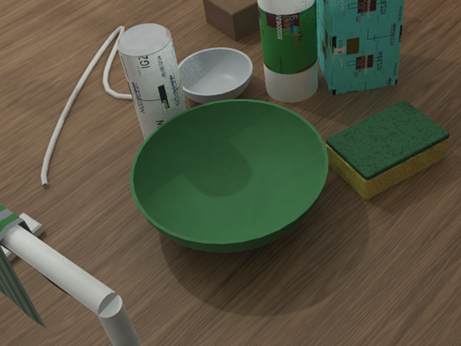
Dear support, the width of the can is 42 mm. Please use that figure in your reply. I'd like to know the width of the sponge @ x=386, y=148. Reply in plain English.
57 mm

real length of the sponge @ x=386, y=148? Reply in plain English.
85 mm.

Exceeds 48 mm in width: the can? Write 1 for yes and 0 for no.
0

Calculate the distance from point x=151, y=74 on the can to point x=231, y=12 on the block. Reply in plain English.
I get 185 mm.

